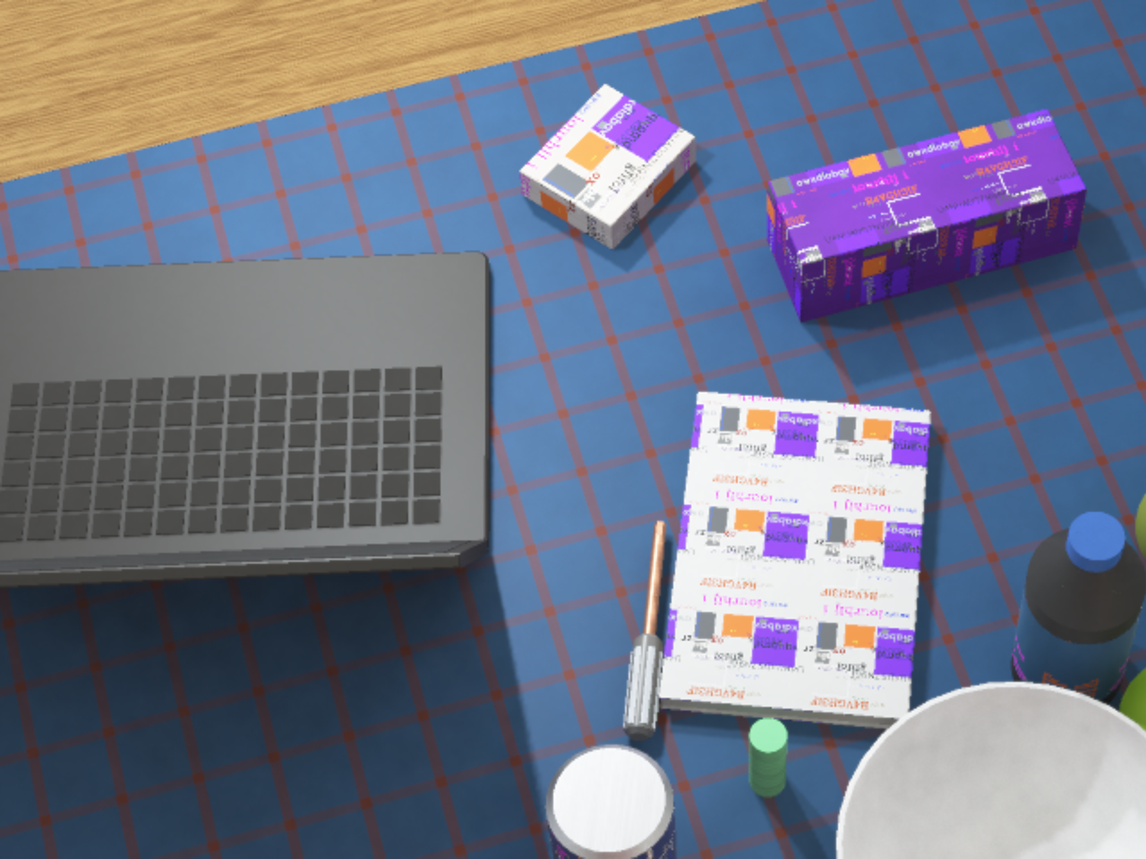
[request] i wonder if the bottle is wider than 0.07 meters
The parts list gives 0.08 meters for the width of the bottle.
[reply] Yes
